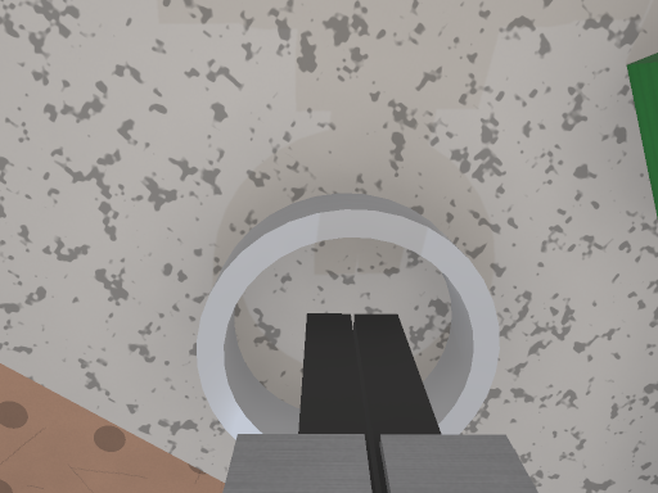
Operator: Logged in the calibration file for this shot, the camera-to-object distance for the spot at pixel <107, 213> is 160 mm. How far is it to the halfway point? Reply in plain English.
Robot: That would be 80 mm.
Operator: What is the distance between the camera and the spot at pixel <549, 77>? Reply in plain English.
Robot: 154 mm.
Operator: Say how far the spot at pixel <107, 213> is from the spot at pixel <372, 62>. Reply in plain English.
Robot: I get 96 mm.
